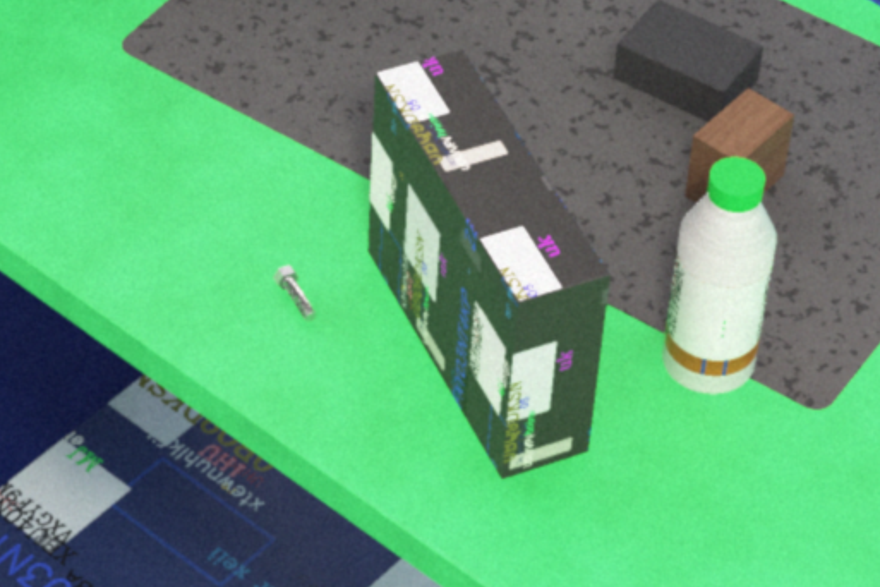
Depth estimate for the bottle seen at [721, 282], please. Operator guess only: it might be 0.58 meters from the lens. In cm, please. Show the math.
Physical size ≈ 5.1 cm
Endpoints: (675, 267), (766, 282)
Apparent size = sqrt((766 - 675)^2 + (282 - 267)^2) = 92 px
Focal length ≈ 3180 px
Depth = focal length * physical size / apparent size = 3180 * 5.1 / 92 = 176.3 cm
